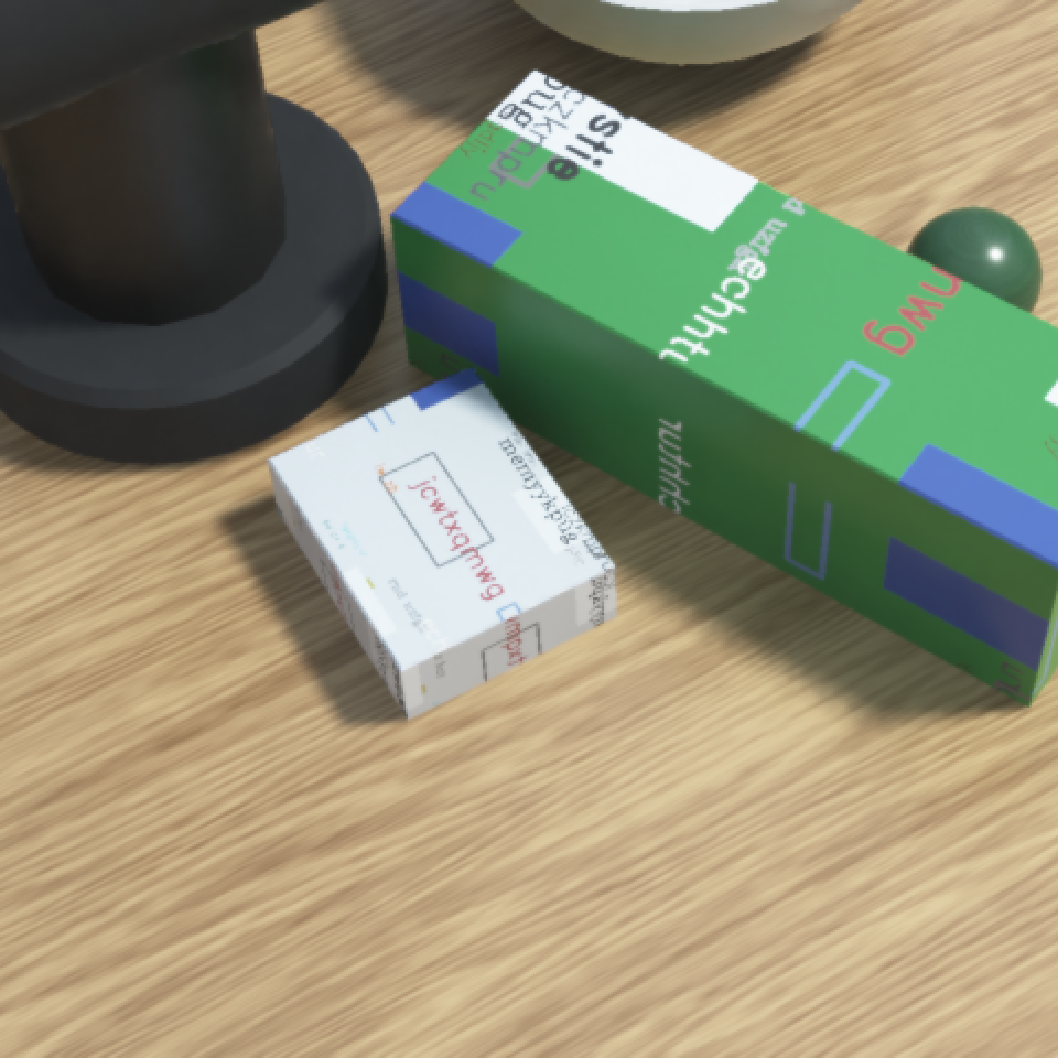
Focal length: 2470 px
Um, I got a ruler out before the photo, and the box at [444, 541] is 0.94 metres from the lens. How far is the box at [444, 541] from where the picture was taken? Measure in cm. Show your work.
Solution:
Distance from the camera ≈ 94.0 cm (your figure)
No estimate is needed, so the answer is 94.0 cm.
